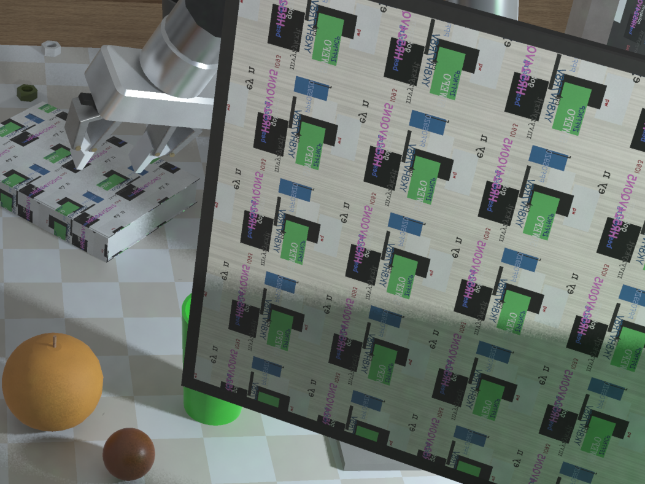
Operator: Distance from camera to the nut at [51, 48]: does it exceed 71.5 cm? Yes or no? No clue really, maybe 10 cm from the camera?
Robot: Yes
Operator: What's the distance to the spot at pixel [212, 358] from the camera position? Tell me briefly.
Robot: Approximately 96.6 cm.
